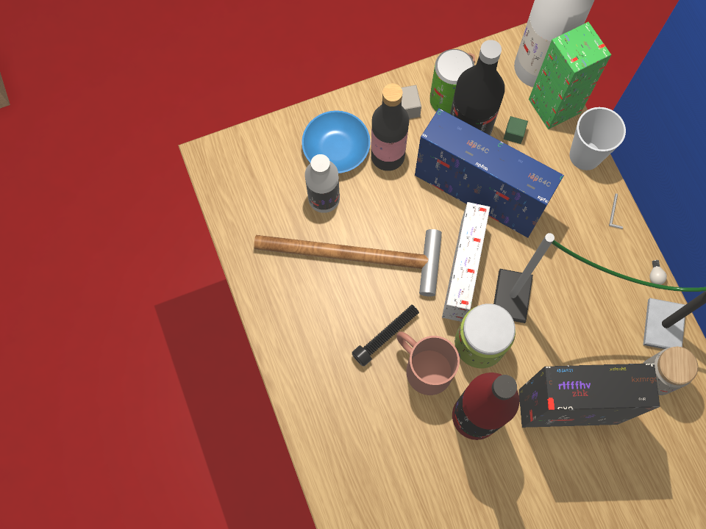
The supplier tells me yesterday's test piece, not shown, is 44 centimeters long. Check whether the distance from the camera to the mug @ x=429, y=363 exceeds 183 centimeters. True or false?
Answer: false
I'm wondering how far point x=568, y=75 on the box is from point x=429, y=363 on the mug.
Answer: 51 centimeters
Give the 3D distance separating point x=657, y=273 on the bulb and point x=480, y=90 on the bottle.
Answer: 43 centimeters
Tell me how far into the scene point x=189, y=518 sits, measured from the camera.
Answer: 223 centimeters
